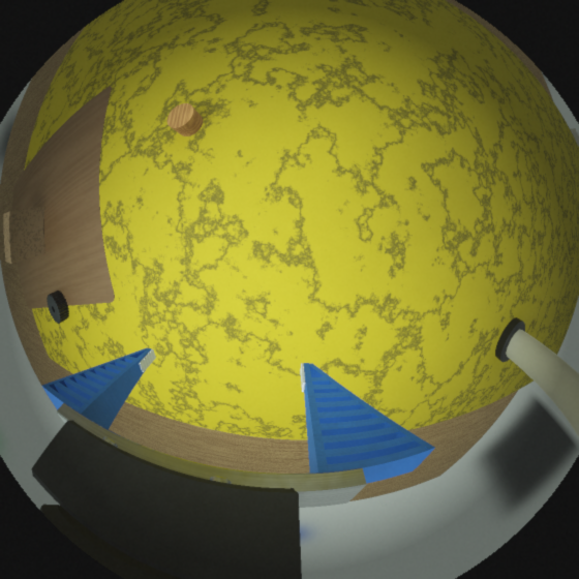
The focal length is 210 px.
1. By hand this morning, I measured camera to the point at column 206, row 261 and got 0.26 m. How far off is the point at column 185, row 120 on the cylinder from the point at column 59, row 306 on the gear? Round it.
0.47 m
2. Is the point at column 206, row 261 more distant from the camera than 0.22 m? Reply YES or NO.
YES
